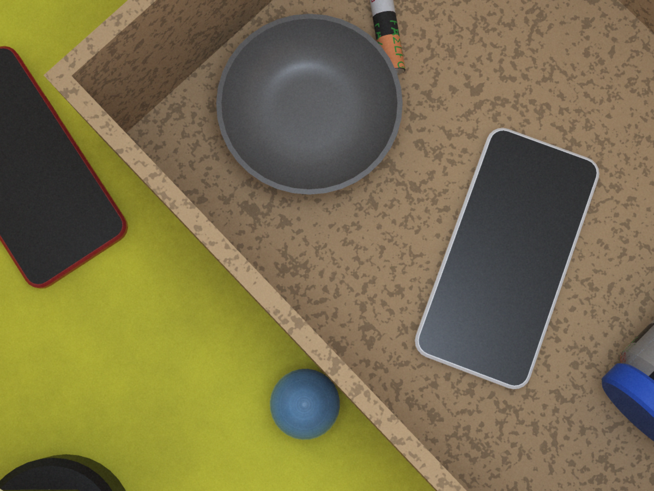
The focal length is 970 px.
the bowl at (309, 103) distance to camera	586 millimeters
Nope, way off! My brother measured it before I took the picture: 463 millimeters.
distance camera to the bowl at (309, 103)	463 millimeters
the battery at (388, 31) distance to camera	460 millimeters
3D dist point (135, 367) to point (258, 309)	63 millimeters
